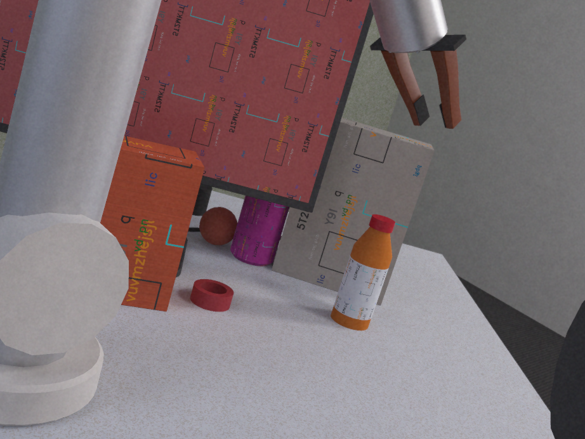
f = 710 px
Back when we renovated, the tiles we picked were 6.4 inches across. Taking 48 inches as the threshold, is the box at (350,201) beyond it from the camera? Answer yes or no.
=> No.
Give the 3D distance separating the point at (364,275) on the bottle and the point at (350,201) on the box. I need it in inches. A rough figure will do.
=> In the real scene, the point at (364,275) on the bottle and the point at (350,201) on the box are separated by 5 inches, point to point.
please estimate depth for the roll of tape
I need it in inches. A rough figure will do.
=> Measured from the camera, the roll of tape is 32 inches away.
